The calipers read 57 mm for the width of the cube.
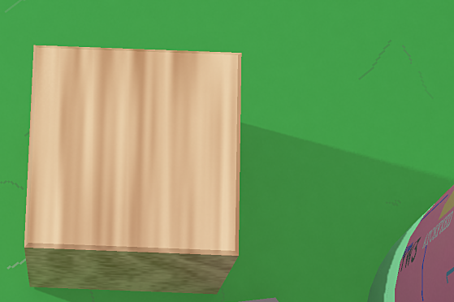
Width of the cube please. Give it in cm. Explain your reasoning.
Real size = 5.7 cm (as stated)
So the width is 5.7 cm.
